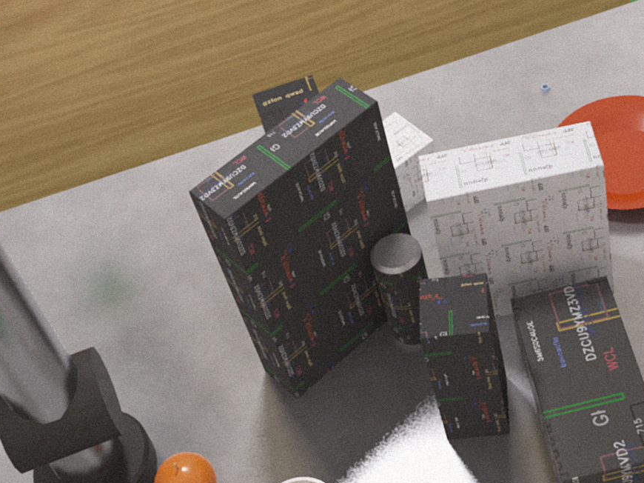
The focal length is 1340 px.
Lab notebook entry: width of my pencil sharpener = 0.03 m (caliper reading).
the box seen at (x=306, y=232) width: 0.2 m
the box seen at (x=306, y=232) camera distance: 1.3 m
